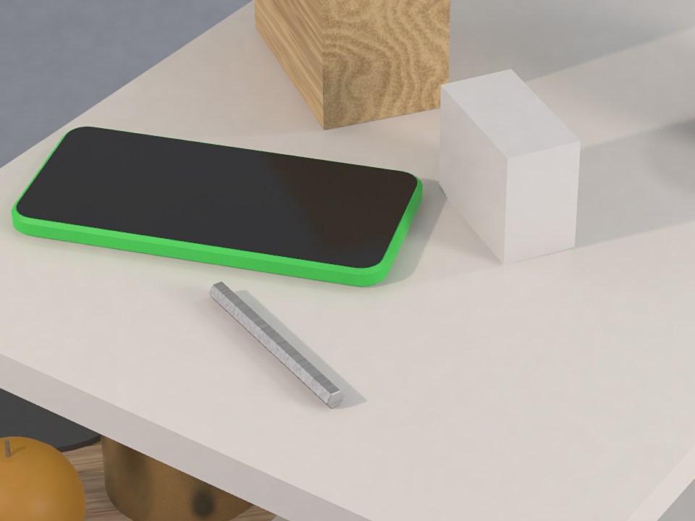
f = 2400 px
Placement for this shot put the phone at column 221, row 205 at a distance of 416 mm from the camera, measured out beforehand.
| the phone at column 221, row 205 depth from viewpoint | 416 mm |
